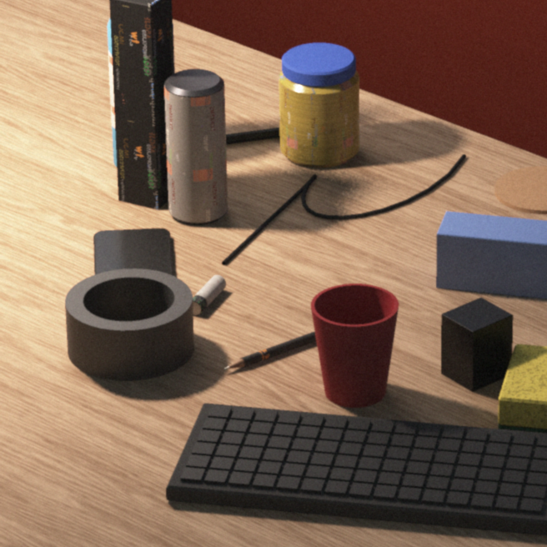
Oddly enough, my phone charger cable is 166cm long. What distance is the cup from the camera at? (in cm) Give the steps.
Real size ≈ 10.2 cm
Endpoints: (354, 283), (354, 407)
Size in pixels = 407 − 283 = 124 px
Focal length ≈ 3310 px
Distance = focal length × real size / size in pixels = 3310 × 10.2 / 124 = 272.3 cm
